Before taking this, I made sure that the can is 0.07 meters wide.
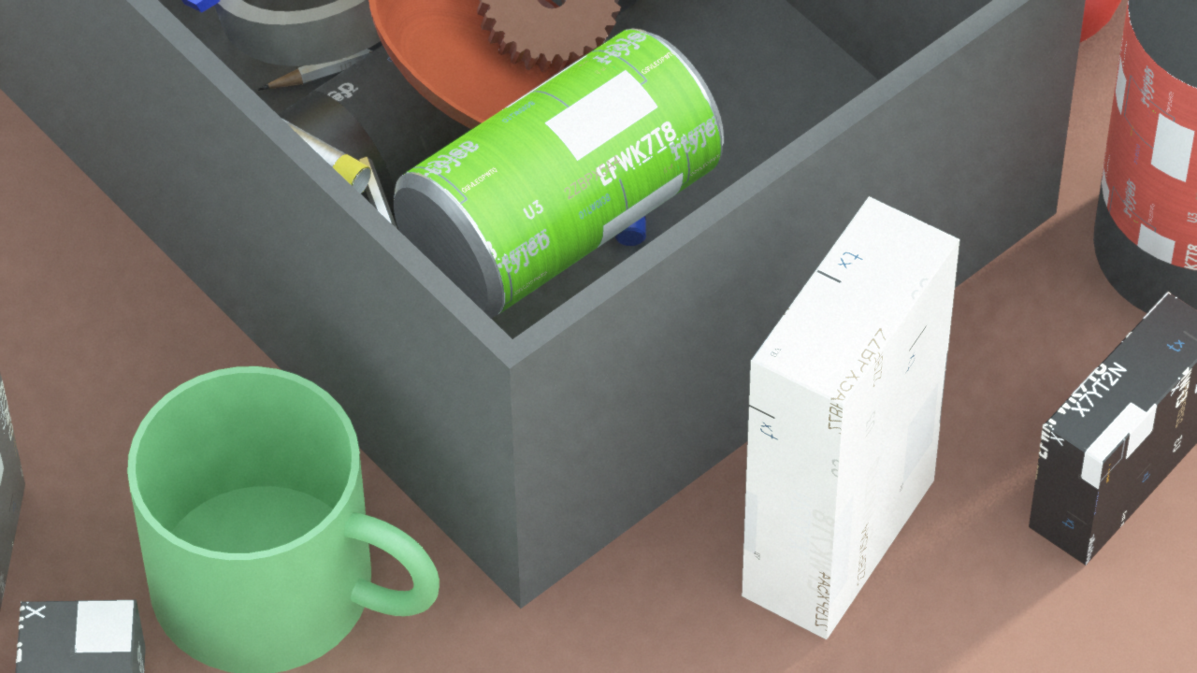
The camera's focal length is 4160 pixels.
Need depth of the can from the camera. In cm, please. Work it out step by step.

Physical size ~ 7.0 cm (from the question)
Opposite edges: (515, 102), (608, 239)
Size in the image = sqrt((608 - 515)**2 + (239 - 102)**2) = 166 px
Depth = focal length * physical size / size in the image = 4160 * 7.0 / 166 = 175.4 cm
